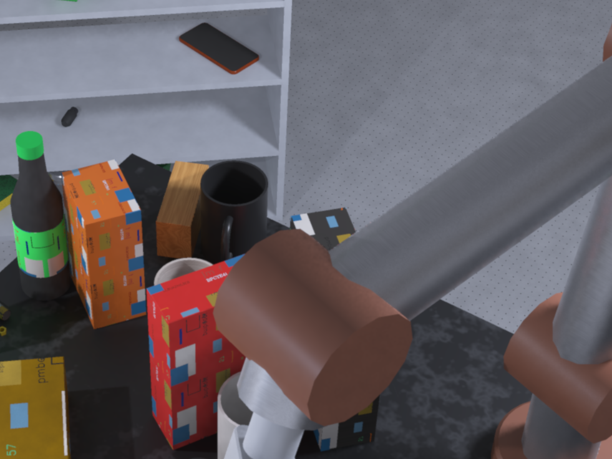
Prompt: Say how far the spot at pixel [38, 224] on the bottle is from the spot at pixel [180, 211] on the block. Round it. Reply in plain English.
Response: Around 20 cm, point to point.

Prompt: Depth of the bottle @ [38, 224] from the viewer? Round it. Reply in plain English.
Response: 167 cm or so.

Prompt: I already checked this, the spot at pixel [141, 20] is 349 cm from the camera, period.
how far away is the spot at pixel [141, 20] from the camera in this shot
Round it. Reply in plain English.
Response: 349 cm, going by the figure you gave.

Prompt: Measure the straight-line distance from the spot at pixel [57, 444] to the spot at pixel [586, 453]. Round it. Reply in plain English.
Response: I get 55 cm.

